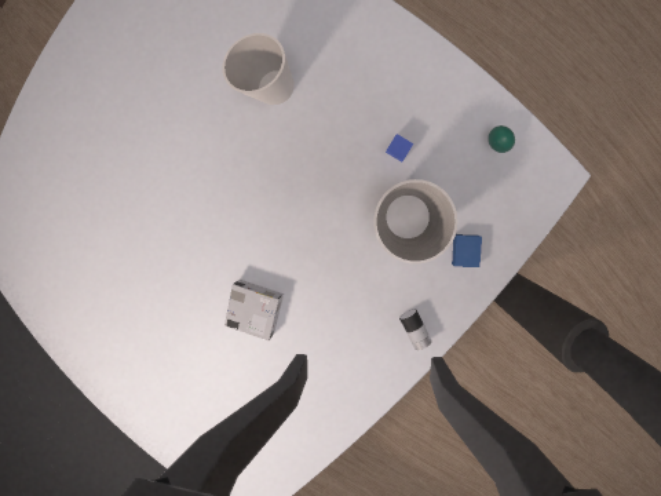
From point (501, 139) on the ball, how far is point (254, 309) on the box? 386 mm
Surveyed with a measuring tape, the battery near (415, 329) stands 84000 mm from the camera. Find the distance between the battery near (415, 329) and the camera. About 465 mm, going by the photo. Is 84000 mm a typo?
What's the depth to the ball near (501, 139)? 410 mm
